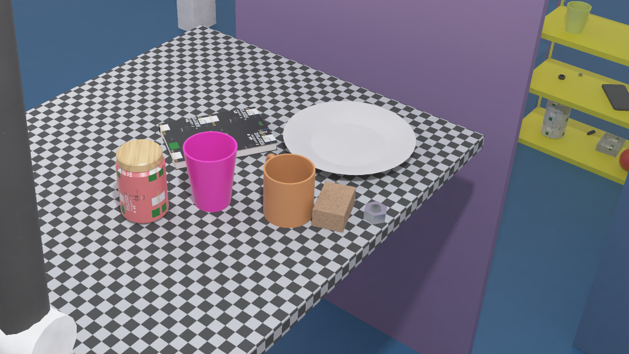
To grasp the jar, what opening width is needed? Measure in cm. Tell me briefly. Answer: About 7 cm.
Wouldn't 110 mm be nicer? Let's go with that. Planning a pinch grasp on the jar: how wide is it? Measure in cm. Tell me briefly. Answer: It measures about 7 cm.
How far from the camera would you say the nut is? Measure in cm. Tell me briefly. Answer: 121.6 cm from the camera.
